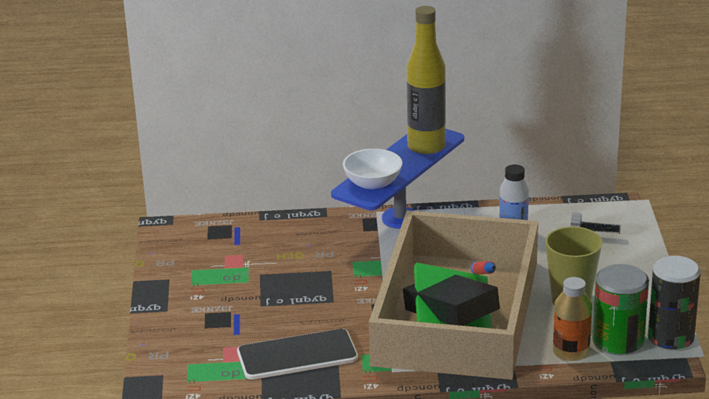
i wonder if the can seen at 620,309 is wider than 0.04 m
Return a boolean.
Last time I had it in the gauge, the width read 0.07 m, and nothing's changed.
True
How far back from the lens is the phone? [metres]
2.42
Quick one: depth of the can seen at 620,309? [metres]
2.38
